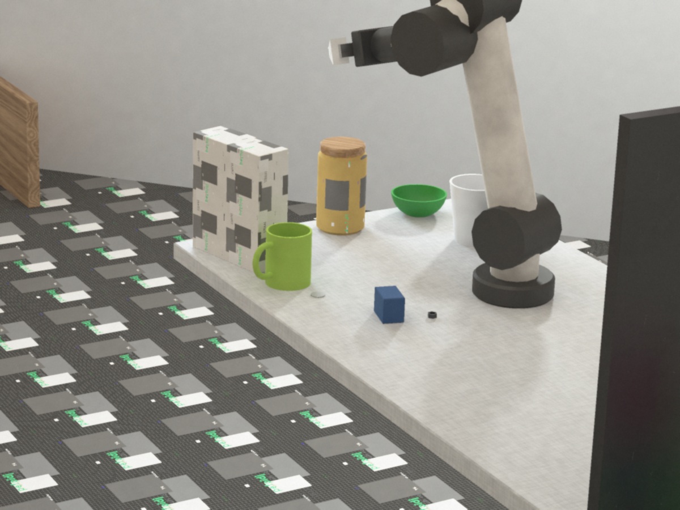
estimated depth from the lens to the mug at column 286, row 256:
304 cm
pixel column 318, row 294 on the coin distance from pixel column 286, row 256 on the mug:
8 cm
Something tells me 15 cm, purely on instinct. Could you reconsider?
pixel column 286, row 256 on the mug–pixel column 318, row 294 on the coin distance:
8 cm
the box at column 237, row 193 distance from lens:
312 cm
